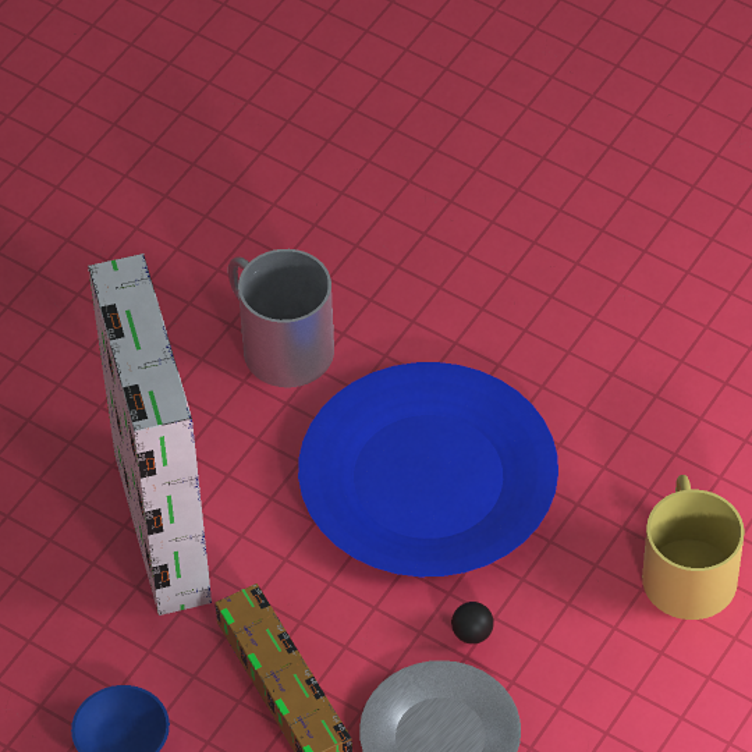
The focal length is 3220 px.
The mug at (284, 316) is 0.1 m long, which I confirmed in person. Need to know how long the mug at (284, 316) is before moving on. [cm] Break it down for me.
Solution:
Actual size = 10.0 cm (from the question)
Answer: 10.0 cm
